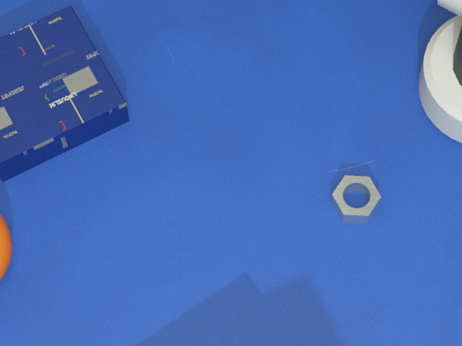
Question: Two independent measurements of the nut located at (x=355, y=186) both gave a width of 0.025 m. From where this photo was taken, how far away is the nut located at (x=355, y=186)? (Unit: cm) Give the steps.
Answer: True size = 2.5 cm (your figure)
Edges: (332, 198), (379, 200)
Apparent size = sqrt((379 - 332)^2 + (200 - 198)^2) = 47 px
Focal length: about 1420 px
Distance from the camera = focal length * true size / apparent size = 1420 * 2.5 / 47 = 75.5 cm
